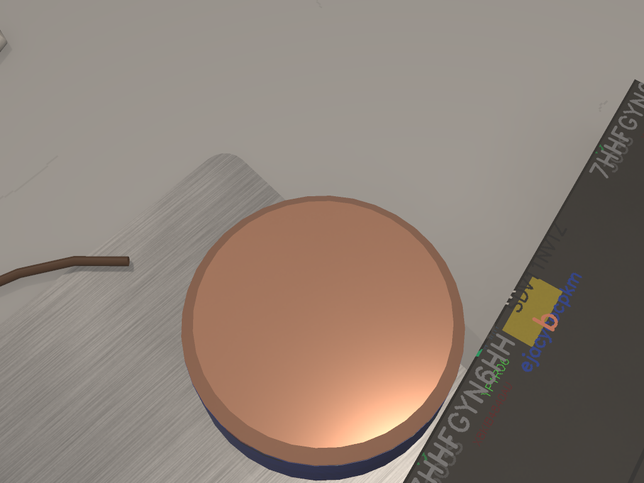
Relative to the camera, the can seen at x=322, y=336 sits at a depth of 24.6 cm.
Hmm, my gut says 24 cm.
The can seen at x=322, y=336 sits 24.6 cm from the camera.
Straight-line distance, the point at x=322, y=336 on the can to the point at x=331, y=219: 3.8 cm.
